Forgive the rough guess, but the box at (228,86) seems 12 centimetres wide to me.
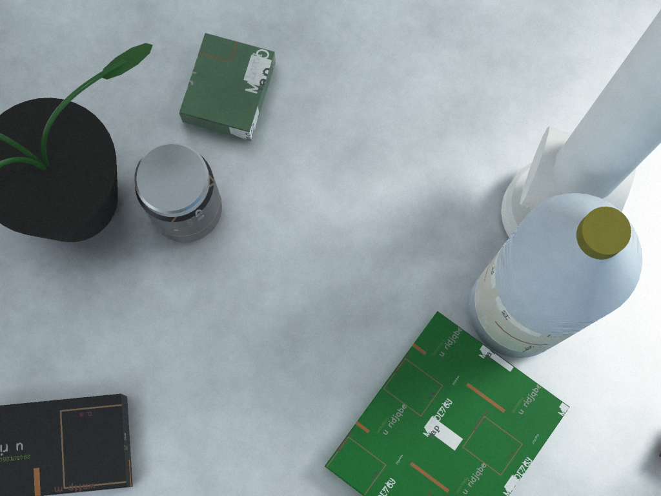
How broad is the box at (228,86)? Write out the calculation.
Distance from the camera ≈ 99.8 cm
Edge pixels: (191, 75), (264, 97)
Size in pixels = √((264 − 191)² + (97 − 75)²) = 76 px
Focal length ≈ 1120 px
True size = distance from the camera × size in pixels ÷ focal length = 99.8 × 76 ÷ 1120 = 6.8 cm
